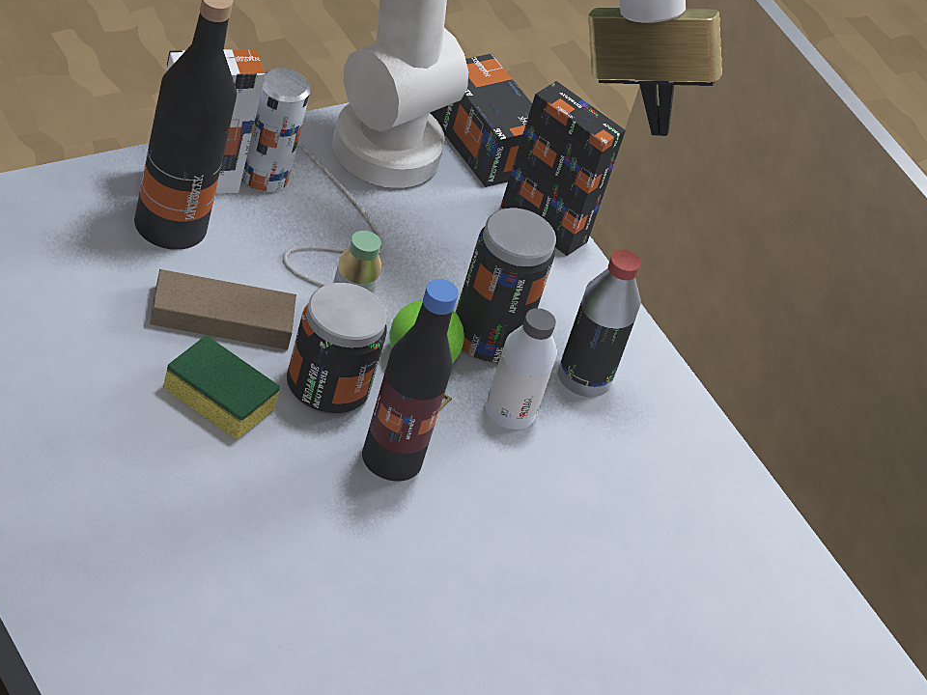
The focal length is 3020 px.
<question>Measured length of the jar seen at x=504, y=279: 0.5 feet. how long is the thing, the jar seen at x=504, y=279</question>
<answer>0.5 feet.</answer>
